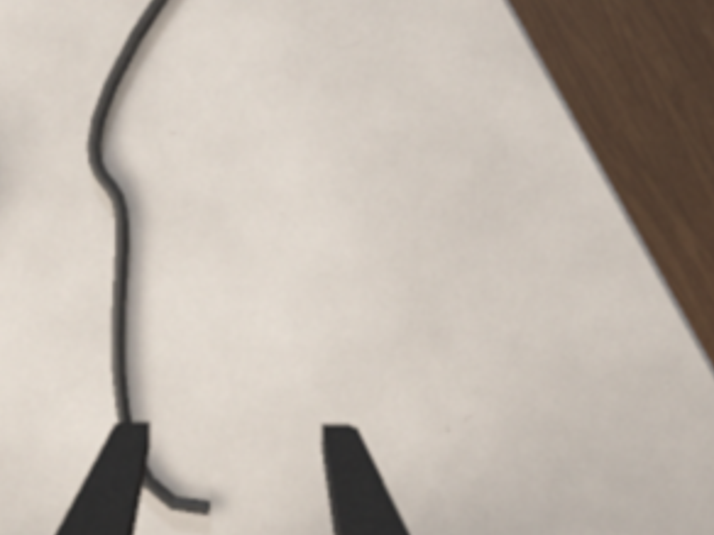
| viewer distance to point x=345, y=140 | 11.2 in |
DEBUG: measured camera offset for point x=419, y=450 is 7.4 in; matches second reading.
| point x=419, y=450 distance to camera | 7.4 in |
